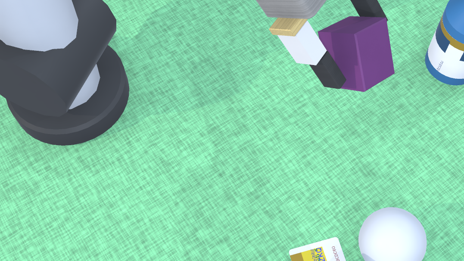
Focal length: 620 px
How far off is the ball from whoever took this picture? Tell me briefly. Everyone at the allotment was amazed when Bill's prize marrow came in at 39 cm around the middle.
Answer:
About 58.4 cm.
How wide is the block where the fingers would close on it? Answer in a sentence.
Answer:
That'd be about 4.3 cm.
